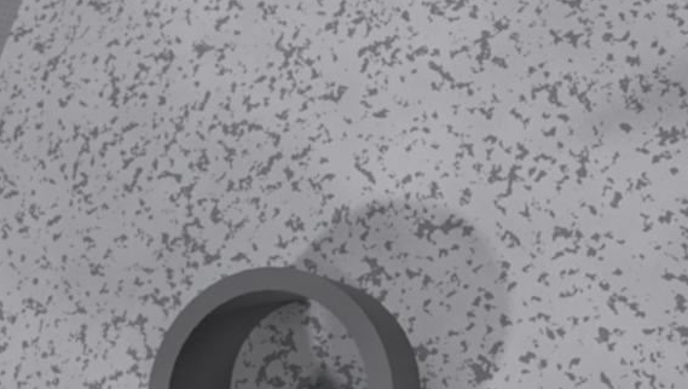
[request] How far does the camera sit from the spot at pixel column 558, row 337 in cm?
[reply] The z-distance from the camera to the spot at pixel column 558, row 337 is 24 centimetres.
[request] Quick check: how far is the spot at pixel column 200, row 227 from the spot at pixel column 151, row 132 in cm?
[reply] A string stretched from the spot at pixel column 200, row 227 to the spot at pixel column 151, row 132 would measure 6 centimetres.
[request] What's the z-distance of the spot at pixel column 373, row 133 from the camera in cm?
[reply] Seen from the camera, the spot at pixel column 373, row 133 lies at a depth of 28 centimetres.
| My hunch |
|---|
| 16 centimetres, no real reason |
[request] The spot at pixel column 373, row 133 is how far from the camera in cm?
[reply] The camera sees the spot at pixel column 373, row 133 at a depth of 28 centimetres.
